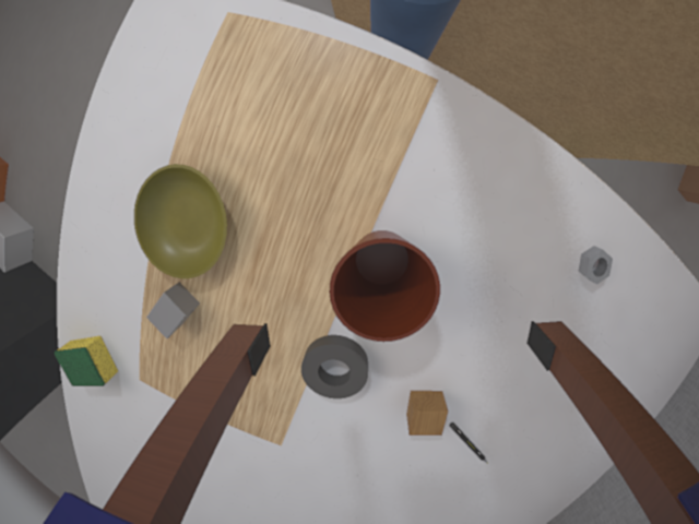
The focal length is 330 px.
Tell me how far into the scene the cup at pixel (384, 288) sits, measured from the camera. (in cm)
28.9

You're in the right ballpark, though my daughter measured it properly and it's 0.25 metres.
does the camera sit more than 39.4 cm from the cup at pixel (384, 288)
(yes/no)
no

